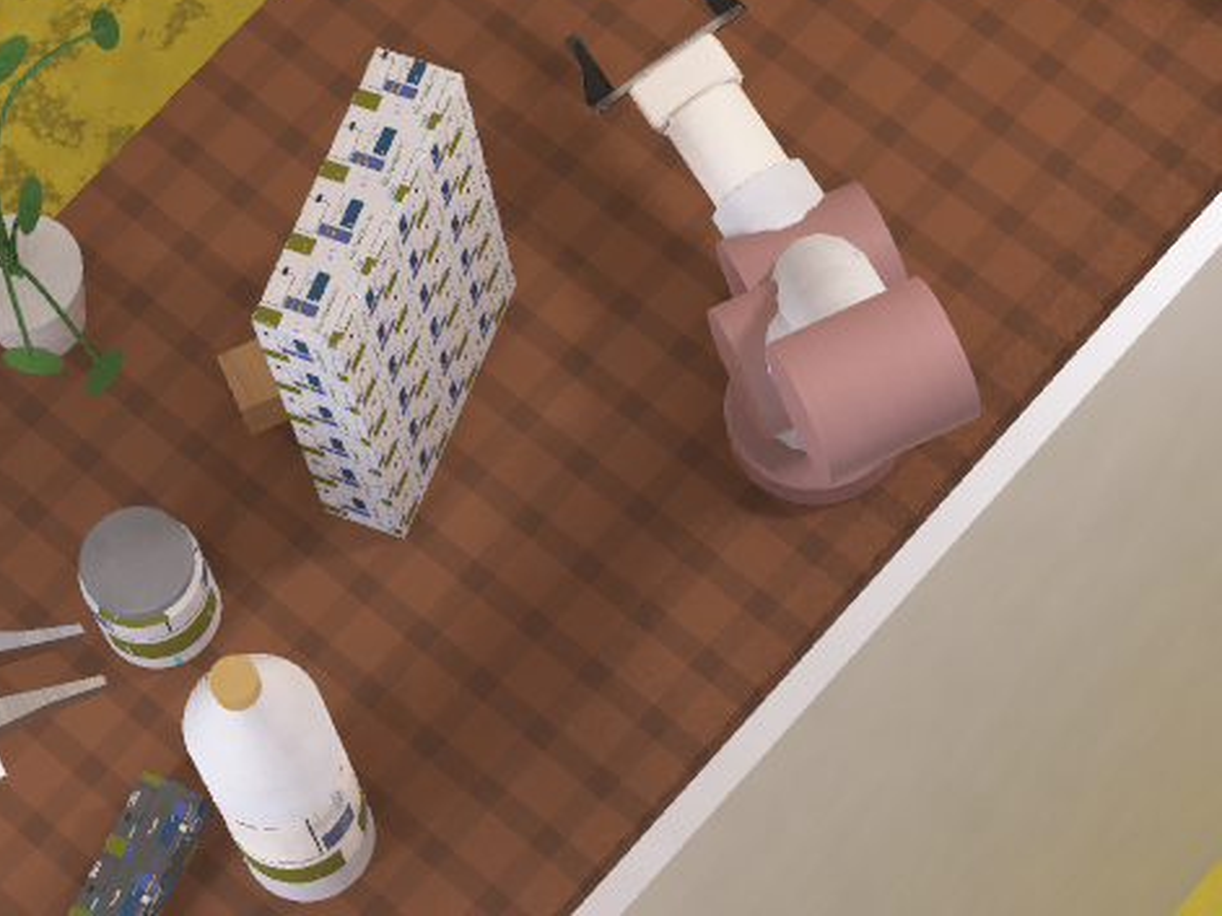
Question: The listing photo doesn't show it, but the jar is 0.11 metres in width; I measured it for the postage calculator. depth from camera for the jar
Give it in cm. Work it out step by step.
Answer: Real size = 11.0 cm (given)
Opposite edges: (93, 614), (202, 559)
Size in pixels = sqrt((202 - 93)**2 + (614 - 559)**2) = 122 px
Focal length ~ 4780 px
Distance from the camera = focal length * real size / size in pixels = 4780 * 11.0 / 122 = 431.0 cm
